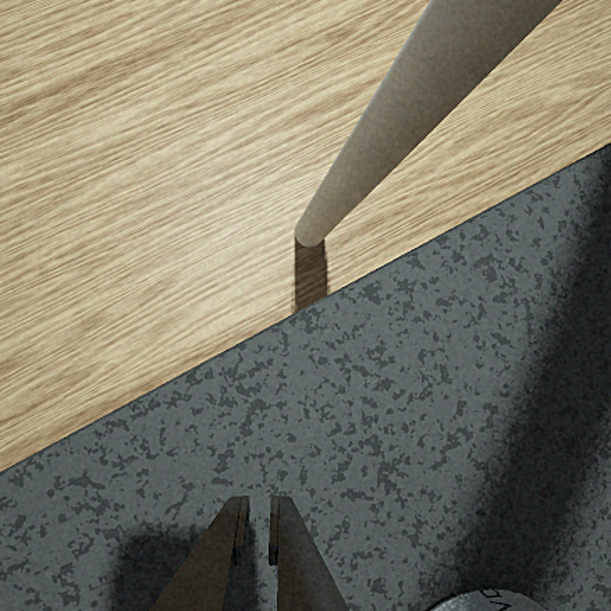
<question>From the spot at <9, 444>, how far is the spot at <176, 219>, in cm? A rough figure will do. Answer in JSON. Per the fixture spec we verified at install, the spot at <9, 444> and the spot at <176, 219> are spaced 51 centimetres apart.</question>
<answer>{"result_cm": 51}</answer>
